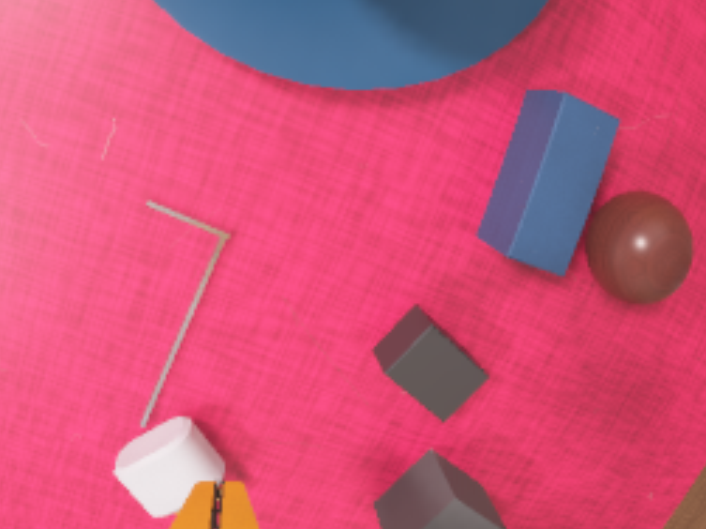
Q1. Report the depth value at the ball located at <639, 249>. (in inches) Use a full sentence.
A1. The ball located at <639, 249> is at a depth of 7.8 inches.

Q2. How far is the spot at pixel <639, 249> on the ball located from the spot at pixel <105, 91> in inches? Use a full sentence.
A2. Between the spot at pixel <639, 249> on the ball and the spot at pixel <105, 91>, the distance is 7.4 inches.

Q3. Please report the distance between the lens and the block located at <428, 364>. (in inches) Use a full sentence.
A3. The distance between the lens and the block located at <428, 364> is 8.4 inches.

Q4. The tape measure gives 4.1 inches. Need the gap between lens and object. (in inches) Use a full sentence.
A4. Along the camera's viewing axis, the block located at <428, 364> is 4.1 inches out.

